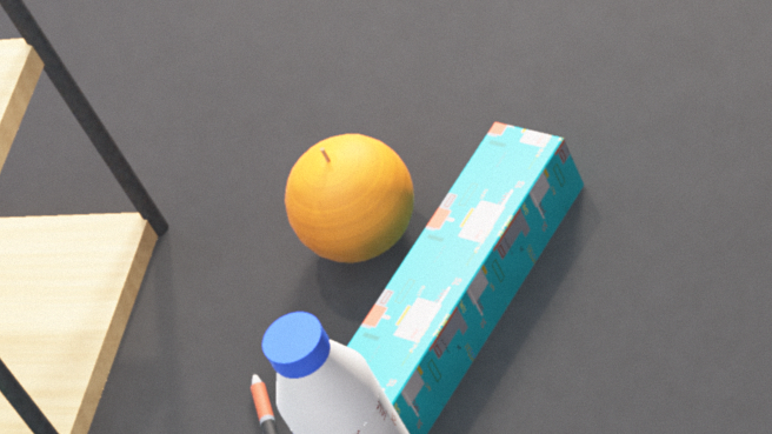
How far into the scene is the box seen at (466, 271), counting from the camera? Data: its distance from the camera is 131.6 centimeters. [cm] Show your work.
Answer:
Depth: about 131.6 cm, as given
So the depth is 131.6 cm.
